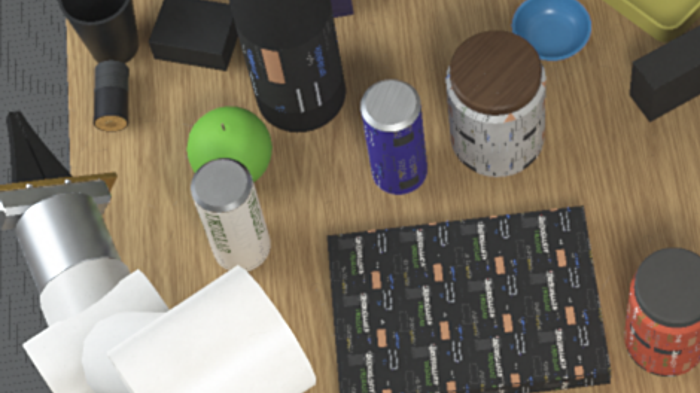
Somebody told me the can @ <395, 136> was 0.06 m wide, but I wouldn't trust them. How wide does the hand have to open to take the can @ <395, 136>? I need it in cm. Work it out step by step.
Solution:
Depth ≈ 154.2 cm
Endpoints: (367, 139), (423, 134)
Size in pixels = √((423 - 367)² + (139 - 134)²) = 56 px
Focal length ≈ 1730 px
True size = depth · size in pixels / focal length = 154.2 · 56 / 1730 = 5.0 cm
